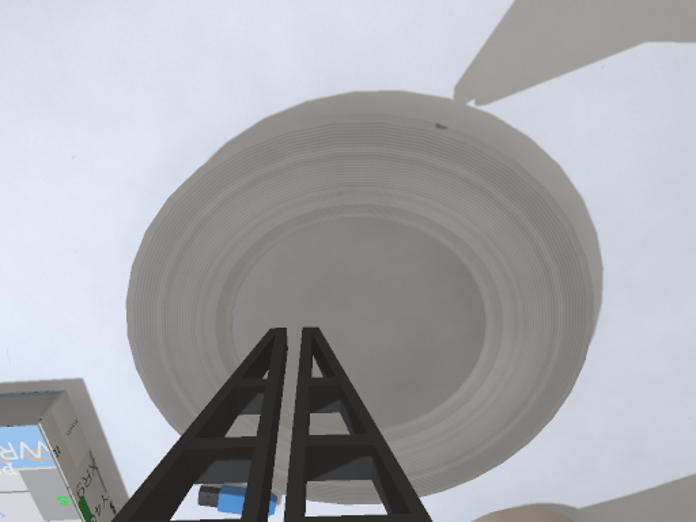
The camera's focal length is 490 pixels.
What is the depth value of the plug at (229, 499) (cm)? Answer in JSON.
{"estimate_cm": 28.9}
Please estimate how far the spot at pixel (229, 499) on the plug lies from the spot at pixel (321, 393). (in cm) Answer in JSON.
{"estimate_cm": 22.6}
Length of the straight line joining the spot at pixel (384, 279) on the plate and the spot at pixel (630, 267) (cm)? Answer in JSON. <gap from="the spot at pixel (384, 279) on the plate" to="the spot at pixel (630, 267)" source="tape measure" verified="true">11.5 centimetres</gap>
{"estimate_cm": 11.5}
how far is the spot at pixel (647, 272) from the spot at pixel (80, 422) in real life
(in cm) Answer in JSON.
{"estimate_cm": 30.2}
